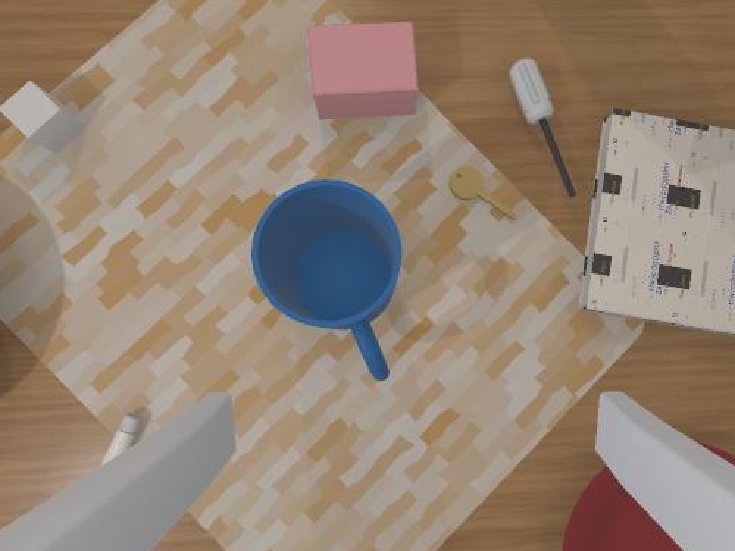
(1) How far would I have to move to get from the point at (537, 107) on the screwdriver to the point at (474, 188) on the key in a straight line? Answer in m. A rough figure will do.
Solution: 0.07 metres.
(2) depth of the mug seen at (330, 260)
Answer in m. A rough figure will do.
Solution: 0.35 metres.
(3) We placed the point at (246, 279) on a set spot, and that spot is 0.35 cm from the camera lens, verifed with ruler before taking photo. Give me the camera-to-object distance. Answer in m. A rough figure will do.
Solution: I think there's been a mix-up: it looks like 0.35 metres, not 0.35 cm.
